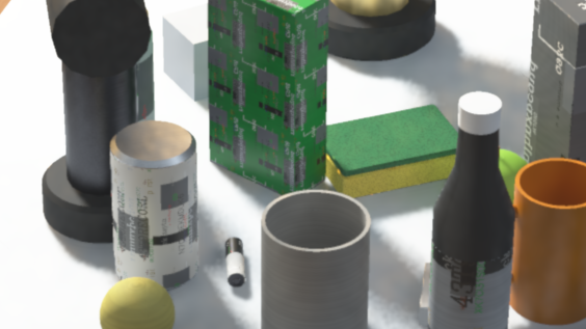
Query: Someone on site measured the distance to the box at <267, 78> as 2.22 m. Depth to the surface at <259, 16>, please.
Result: Along the camera's viewing axis, the surface at <259, 16> is 2.19 m out.
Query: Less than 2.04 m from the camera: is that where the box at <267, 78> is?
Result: no
